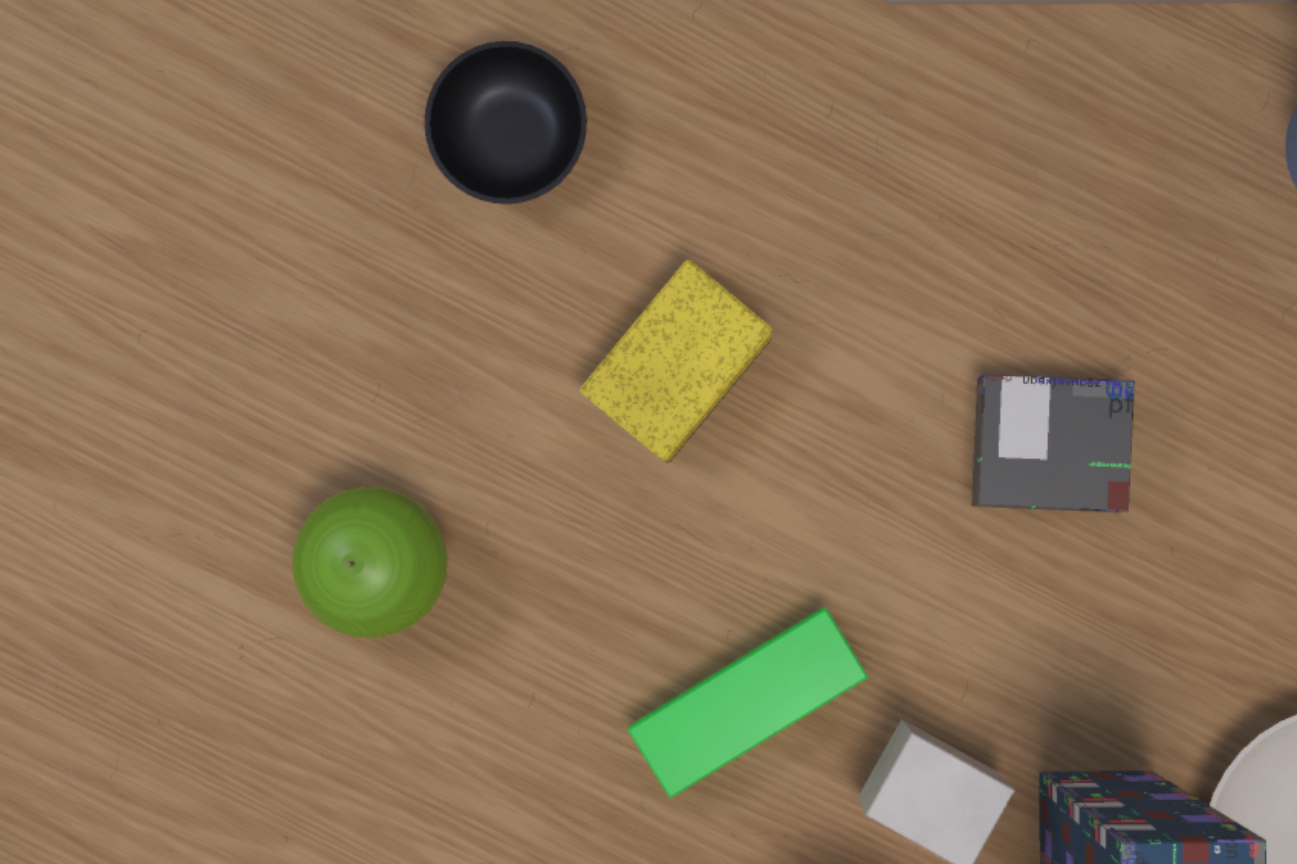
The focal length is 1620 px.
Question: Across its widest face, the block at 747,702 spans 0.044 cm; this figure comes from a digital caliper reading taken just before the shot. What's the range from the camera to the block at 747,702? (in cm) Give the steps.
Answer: 0.044 cm can't be right, so I'll go by the picture.
True size ~ 4.4 cm
Edge pixels: (726, 667), (769, 738)
Size in pixels = sqrt((769 - 726)**2 + (738 - 667)**2) = 83 px
Depth = focal length * true size / size in pixels = 1620 * 4.4 / 83 = 85.9 cm
